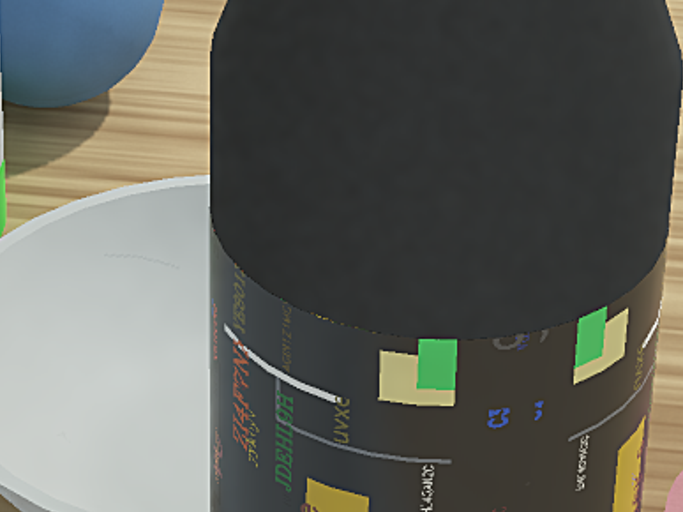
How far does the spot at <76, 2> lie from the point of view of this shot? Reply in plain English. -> The distance from the camera to the spot at <76, 2> is 602 mm.
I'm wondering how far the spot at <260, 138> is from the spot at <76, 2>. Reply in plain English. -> The segment joining the spot at <76, 2> and the spot at <260, 138> has a length of 242 mm.
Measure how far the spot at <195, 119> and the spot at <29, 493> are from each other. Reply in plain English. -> Straight-line distance, the spot at <195, 119> to the spot at <29, 493>: 164 mm.
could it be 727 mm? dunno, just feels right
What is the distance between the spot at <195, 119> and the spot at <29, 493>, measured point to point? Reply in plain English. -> Straight-line distance, the spot at <195, 119> to the spot at <29, 493>: 164 mm.
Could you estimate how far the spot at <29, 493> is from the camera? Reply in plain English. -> Seen from the camera, the spot at <29, 493> lies at a depth of 481 mm.
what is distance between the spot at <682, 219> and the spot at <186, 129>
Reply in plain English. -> As the crow flies, the spot at <682, 219> to the spot at <186, 129> is 105 mm.
